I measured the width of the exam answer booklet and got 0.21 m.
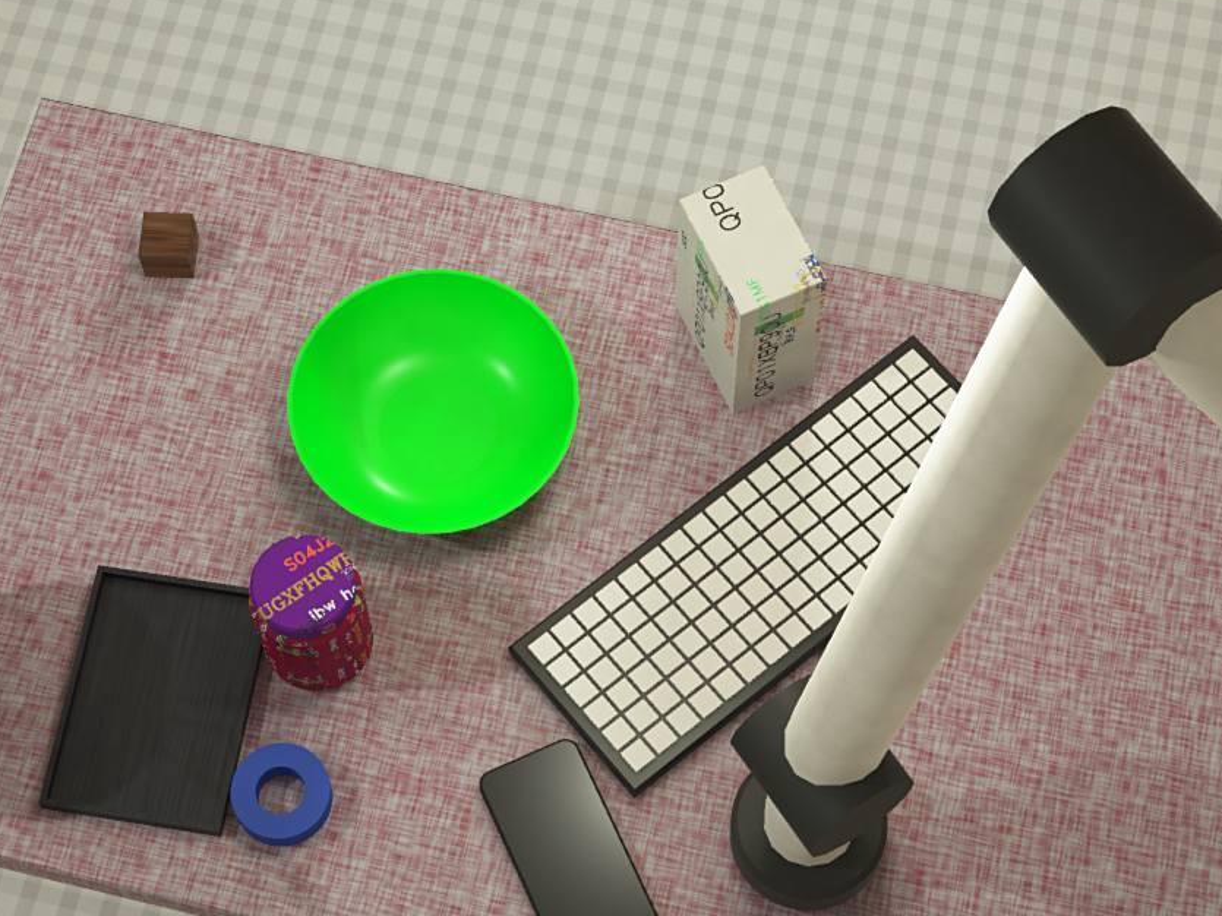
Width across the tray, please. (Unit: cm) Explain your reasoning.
Distance from the camera ≈ 187.0 cm
Endpoints: (70, 681), (245, 720)
Size in the image = √((245 − 70)² + (720 − 681)²) = 179 px
Focal length ≈ 2850 px
Physical size = distance from the camera × size in the image ÷ focal length = 187.0 × 179 ÷ 2850 = 11.7 cm
